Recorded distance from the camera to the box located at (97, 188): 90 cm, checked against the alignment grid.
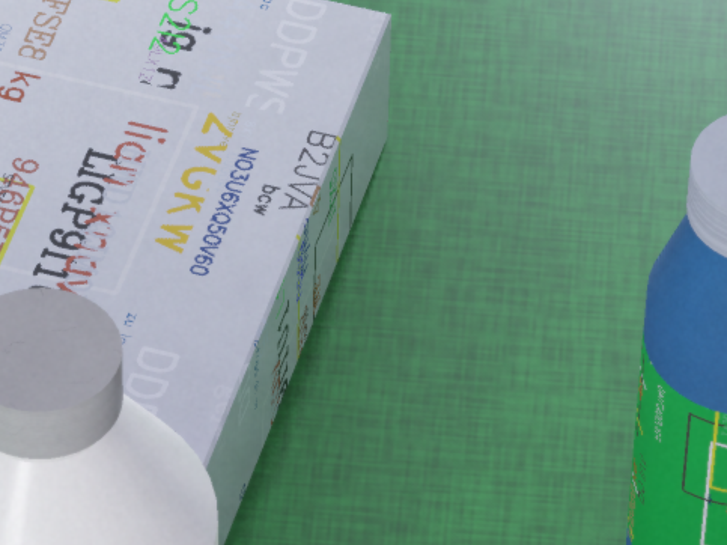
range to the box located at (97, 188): 90 cm
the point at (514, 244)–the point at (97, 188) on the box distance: 7.3 cm
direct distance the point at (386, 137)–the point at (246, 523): 8.3 cm
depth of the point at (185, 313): 88.3 cm
